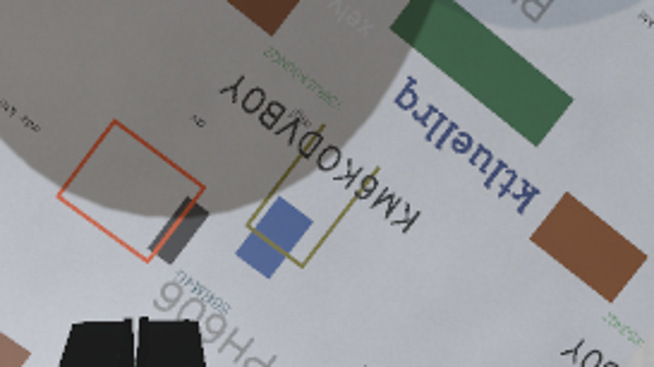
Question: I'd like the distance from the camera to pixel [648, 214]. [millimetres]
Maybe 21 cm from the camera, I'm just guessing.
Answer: 190 mm

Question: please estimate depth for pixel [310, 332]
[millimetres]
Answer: 176 mm

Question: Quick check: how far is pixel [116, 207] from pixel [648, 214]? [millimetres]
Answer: 113 mm

